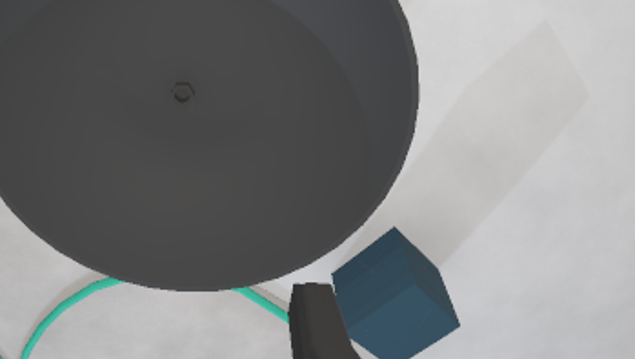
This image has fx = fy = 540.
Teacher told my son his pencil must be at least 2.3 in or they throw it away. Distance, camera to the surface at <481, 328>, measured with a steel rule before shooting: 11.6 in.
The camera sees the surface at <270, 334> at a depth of 10.8 in.
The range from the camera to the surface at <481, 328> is 11.6 in.
